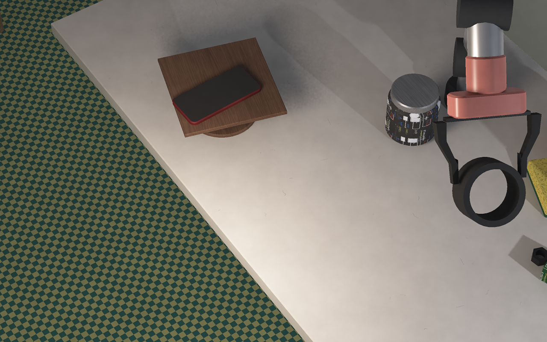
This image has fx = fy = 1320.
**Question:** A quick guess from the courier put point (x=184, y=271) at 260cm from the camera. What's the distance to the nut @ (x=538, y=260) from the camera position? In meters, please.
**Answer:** Approximately 2.09 meters

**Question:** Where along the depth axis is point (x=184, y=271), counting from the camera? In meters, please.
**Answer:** Approximately 3.1 meters

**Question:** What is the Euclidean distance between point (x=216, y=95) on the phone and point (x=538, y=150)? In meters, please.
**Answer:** Approximately 0.56 meters

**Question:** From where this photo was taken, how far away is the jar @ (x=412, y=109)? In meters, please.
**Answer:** Approximately 2.19 meters

